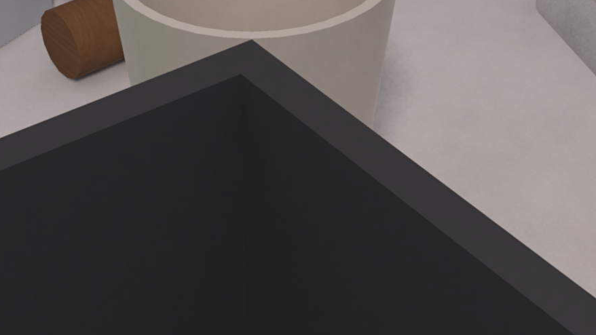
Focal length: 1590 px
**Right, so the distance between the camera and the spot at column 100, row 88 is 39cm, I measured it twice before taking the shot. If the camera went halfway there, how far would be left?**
19.5cm

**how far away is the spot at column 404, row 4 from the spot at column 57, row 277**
about 26.1cm

